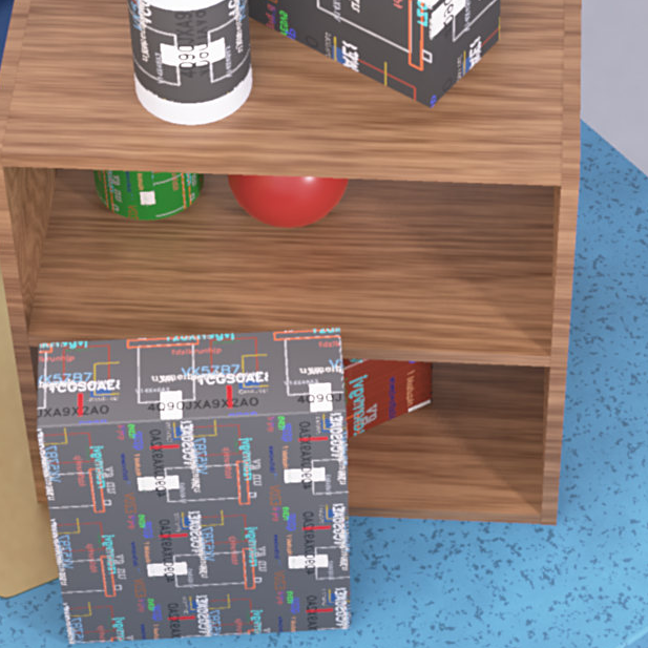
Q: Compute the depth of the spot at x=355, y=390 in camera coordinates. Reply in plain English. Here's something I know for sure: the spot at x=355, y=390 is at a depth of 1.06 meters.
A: The z-distance from the camera to the spot at x=355, y=390 is 1.06 meters.
